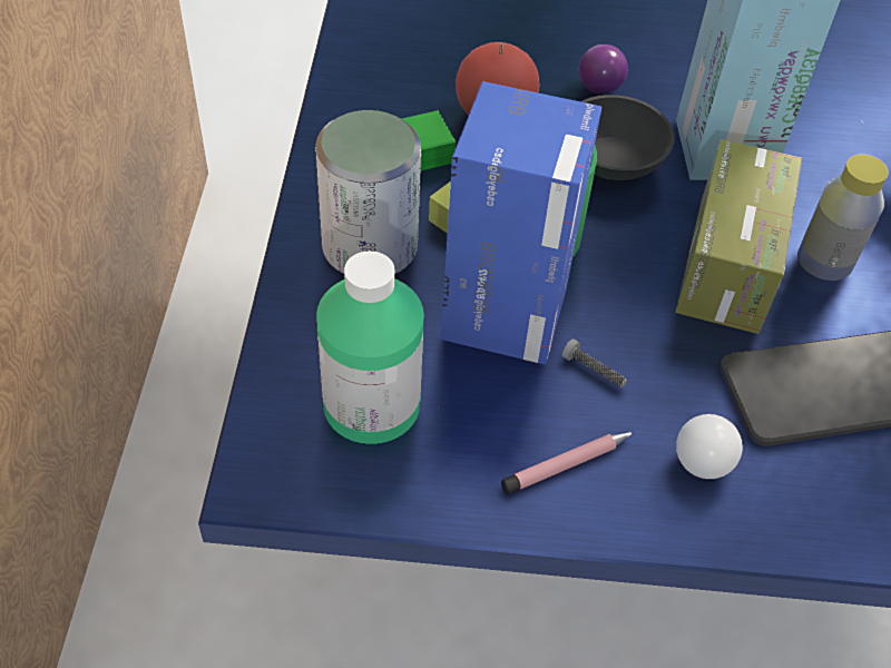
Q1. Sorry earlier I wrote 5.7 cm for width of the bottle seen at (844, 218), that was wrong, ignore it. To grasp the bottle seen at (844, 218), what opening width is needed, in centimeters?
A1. Width-wise, the bottle seen at (844, 218) comes in at 4.4 cm.

